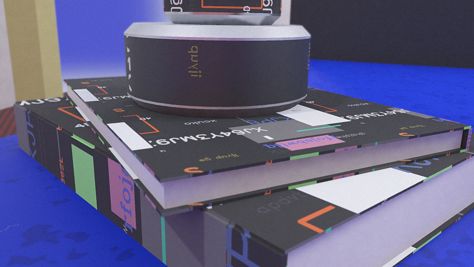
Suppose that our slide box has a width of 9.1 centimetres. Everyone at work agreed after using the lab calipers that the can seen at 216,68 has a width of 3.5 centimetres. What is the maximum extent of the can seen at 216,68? 7.9 centimetres.
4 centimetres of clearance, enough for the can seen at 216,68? Yes.
